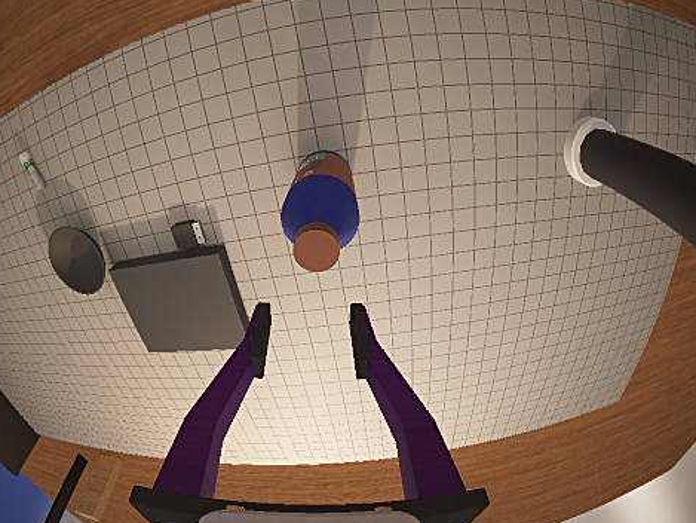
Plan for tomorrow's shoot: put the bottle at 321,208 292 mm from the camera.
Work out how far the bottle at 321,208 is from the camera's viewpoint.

Approx. 240 mm.

